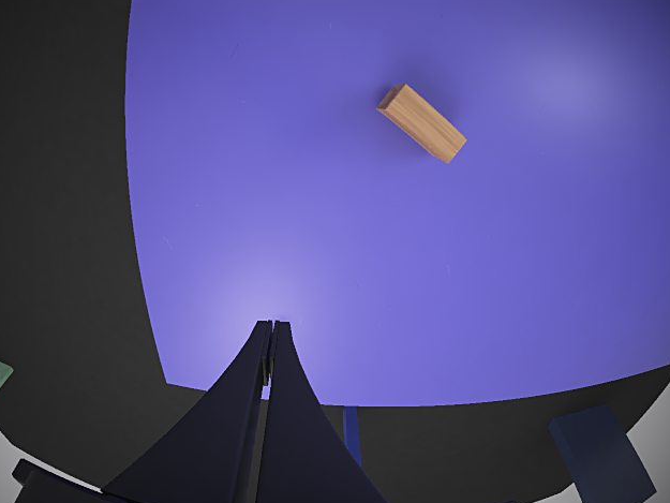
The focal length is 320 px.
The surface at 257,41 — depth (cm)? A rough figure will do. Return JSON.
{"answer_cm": 26}
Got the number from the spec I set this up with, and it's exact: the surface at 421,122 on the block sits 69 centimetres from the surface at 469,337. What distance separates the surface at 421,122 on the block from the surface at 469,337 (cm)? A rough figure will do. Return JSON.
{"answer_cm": 69}
